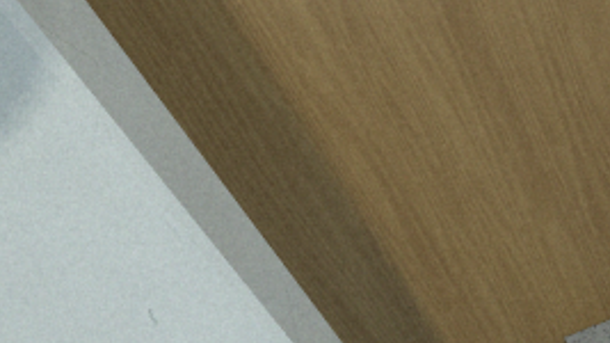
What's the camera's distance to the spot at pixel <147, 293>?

132 millimetres

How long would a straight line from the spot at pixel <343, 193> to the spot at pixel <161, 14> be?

425 millimetres

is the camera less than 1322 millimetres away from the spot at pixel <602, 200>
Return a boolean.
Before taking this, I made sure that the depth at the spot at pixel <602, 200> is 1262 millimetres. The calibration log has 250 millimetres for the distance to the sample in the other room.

true

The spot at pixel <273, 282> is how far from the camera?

143 millimetres

